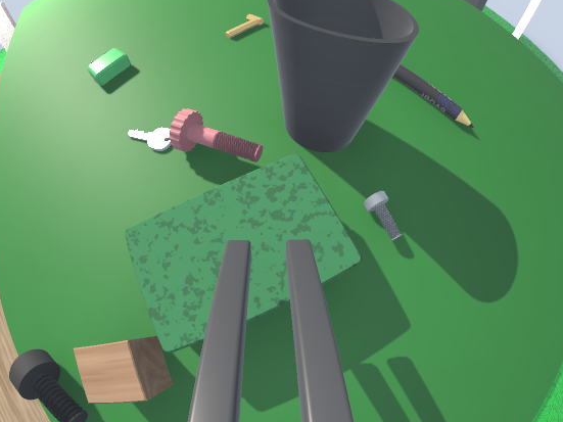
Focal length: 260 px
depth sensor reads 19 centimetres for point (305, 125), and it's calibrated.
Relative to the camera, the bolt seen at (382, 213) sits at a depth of 19 centimetres.
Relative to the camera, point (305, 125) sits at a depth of 19 centimetres.
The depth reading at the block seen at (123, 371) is 11 centimetres.
